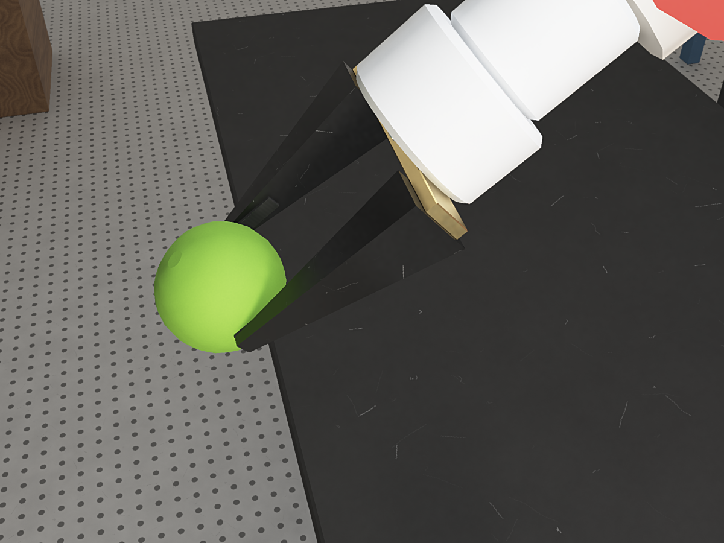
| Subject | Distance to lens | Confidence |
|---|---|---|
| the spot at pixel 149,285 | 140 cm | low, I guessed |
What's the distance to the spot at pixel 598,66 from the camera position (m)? 0.32 m
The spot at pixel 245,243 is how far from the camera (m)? 0.361 m
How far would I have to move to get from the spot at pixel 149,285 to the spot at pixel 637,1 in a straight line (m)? 1.401 m
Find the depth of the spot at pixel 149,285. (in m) 1.591 m
